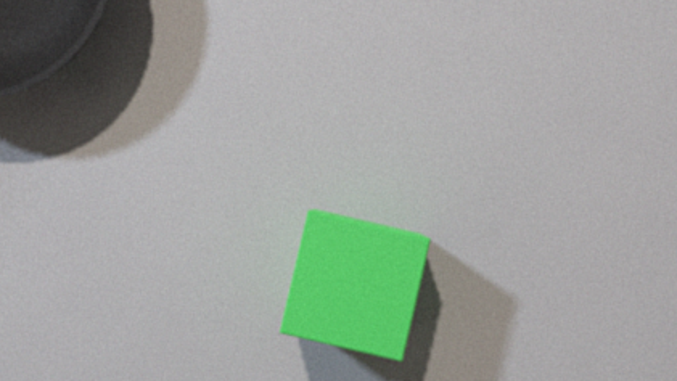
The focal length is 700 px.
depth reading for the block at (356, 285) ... 0.292 m
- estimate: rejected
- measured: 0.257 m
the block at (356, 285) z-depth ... 0.257 m
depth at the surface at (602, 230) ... 0.301 m
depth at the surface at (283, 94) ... 0.306 m
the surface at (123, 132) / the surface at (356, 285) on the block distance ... 0.128 m
